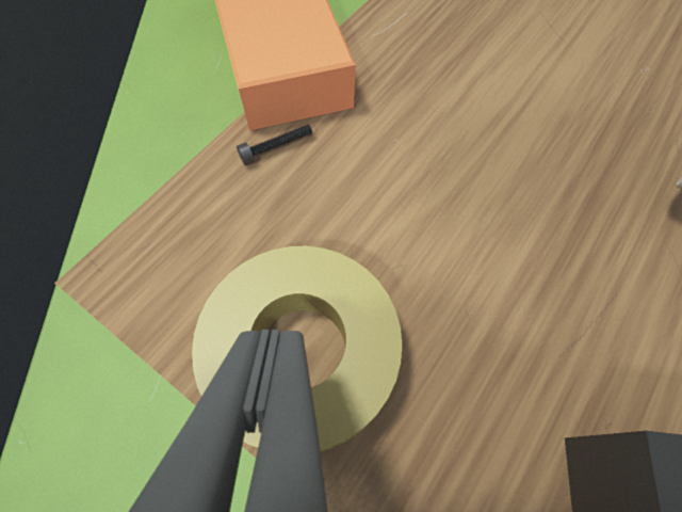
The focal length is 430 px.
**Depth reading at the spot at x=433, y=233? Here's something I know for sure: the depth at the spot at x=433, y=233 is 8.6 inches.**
8.6 inches.

